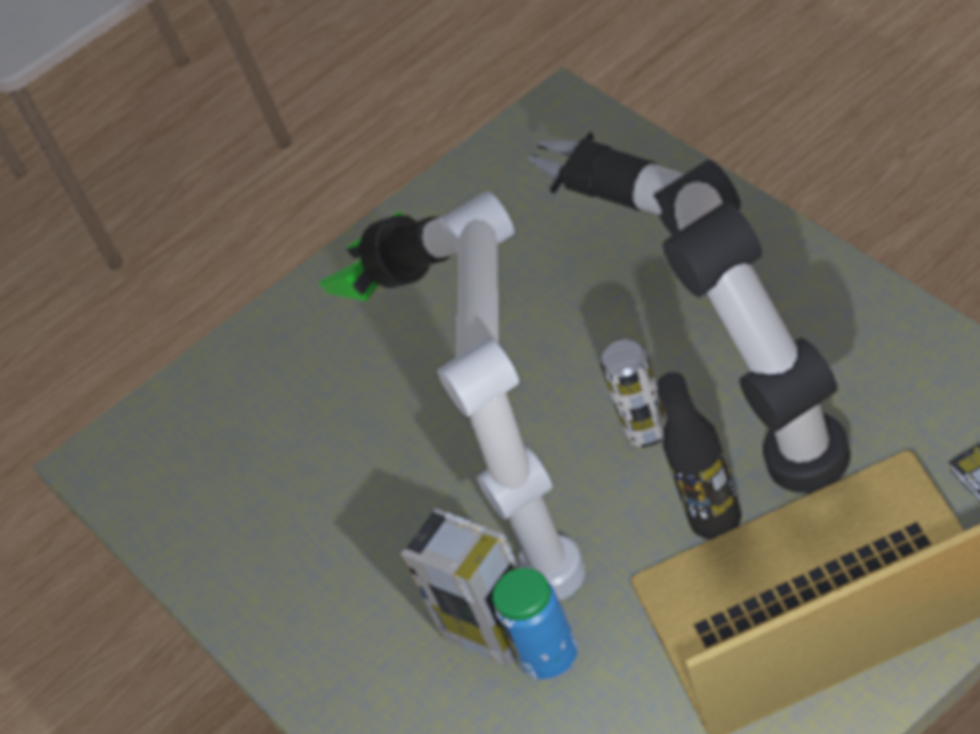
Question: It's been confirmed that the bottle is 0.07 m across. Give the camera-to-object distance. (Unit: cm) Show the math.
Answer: True size: about 7.0 cm (given)
Edges: (667, 463), (721, 445)
Apparent size = sqrt((721 - 667)^2 + (463 - 445)^2) = 57 px
Focal length: about 2270 px
Distance from the camera = focal length * true size / apparent size = 2270 * 7.0 / 57 = 278.8 cm
